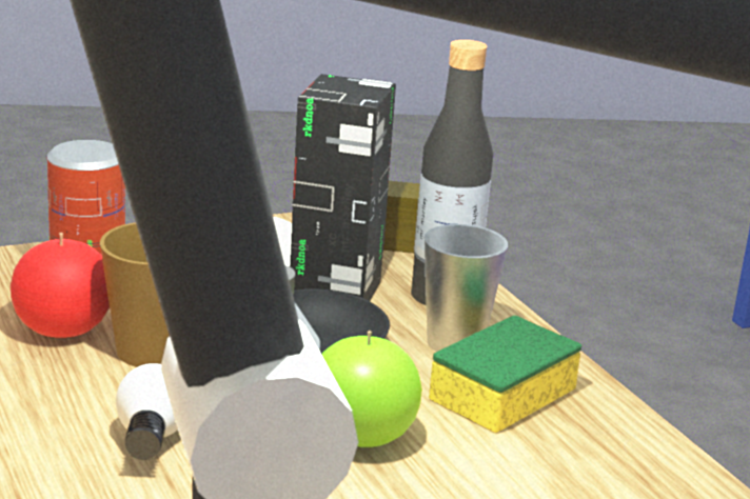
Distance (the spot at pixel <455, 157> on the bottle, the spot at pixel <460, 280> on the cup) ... 11.7 centimetres
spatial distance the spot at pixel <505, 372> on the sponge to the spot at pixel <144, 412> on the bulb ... 27 centimetres
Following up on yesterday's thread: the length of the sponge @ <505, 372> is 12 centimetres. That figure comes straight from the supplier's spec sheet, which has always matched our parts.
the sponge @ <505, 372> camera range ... 104.6 centimetres
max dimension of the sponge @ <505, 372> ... 12 centimetres
